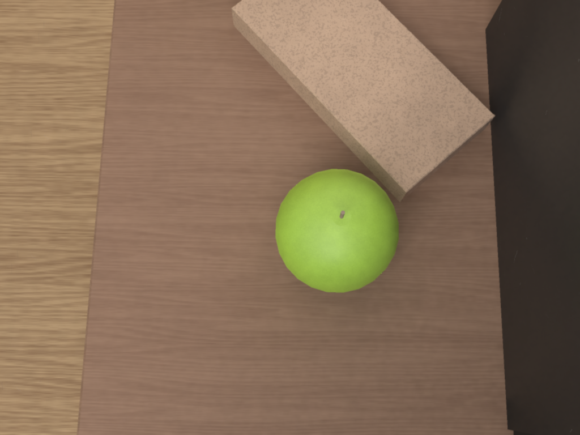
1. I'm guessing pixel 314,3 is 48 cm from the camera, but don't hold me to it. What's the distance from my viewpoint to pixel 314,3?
50.5 cm
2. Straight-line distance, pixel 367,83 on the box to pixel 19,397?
83.1 cm
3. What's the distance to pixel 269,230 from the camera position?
48.9 cm
